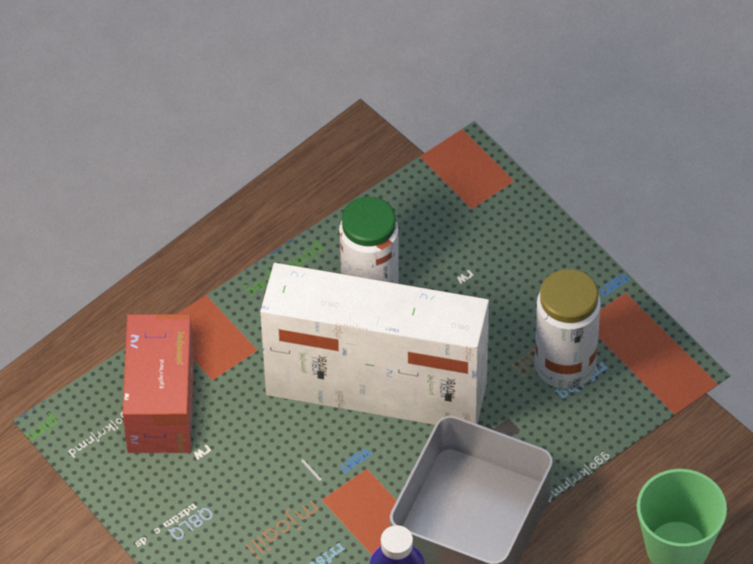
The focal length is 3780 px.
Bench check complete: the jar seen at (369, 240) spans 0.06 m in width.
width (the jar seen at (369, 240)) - 0.06 m.
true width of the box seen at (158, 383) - 0.07 m.
